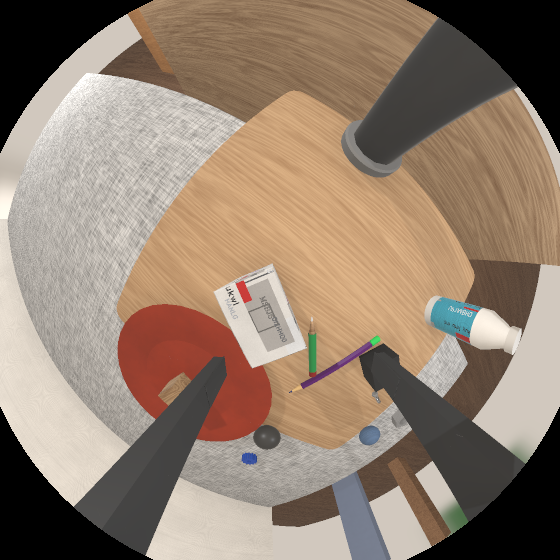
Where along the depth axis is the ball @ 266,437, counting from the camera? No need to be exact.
Roughly 21 cm
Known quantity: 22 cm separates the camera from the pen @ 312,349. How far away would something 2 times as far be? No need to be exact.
44 cm
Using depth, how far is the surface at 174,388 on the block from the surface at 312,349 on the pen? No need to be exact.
Roughly 18 cm
